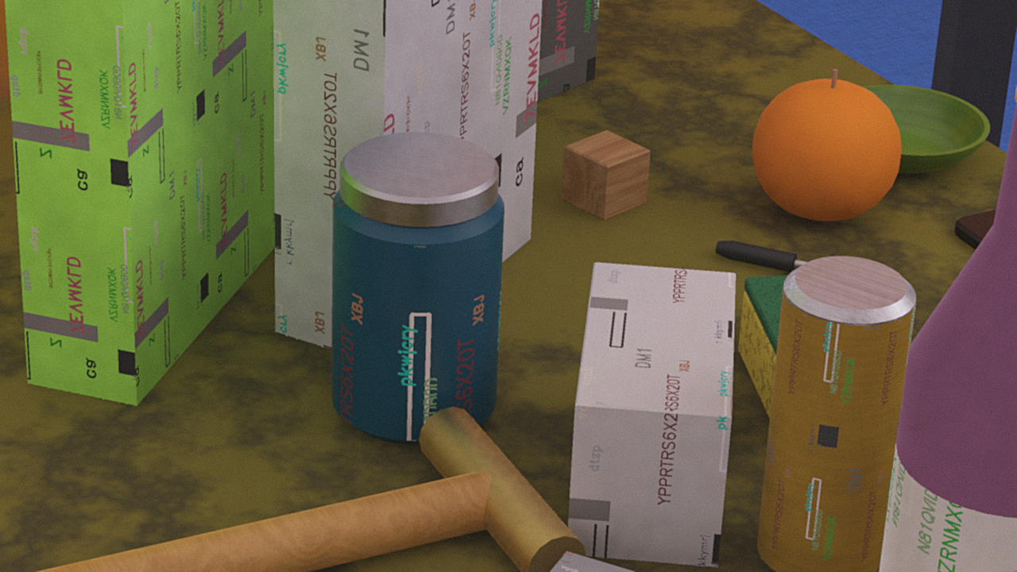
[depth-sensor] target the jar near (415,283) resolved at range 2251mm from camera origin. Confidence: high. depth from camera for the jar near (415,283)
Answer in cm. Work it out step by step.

Distance = 225.1 cm (your figure)
No estimate is needed, so the answer is 225.1 cm.
